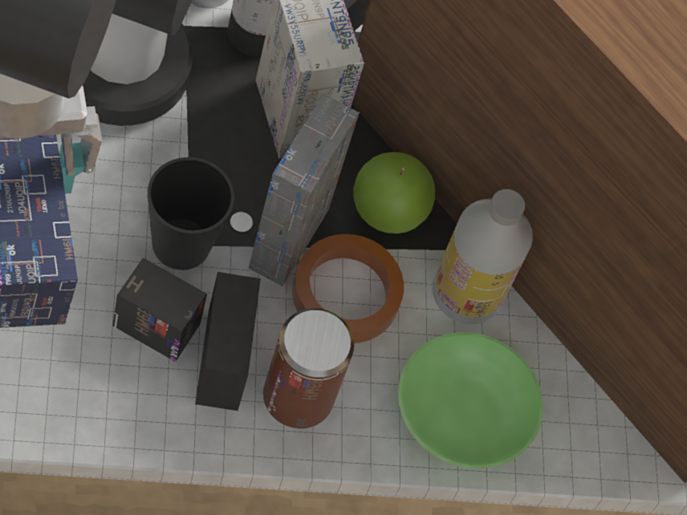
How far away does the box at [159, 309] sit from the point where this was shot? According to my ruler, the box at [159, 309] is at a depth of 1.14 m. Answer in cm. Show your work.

Depth = 114.0 cm (as stated)
There's nothing to calculate: the depth is 114.0 cm.
